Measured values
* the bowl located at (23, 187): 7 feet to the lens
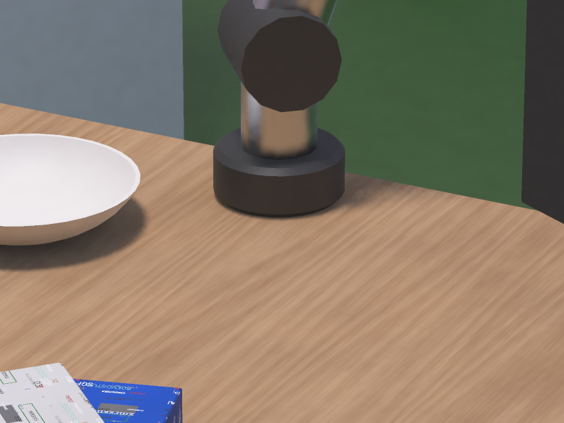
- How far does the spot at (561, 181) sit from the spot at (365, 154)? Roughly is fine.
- The distance from the spot at (365, 154) to the spot at (561, 181) is 6 feet.
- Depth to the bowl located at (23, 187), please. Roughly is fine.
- The camera is separated from the bowl located at (23, 187) by 7 feet.
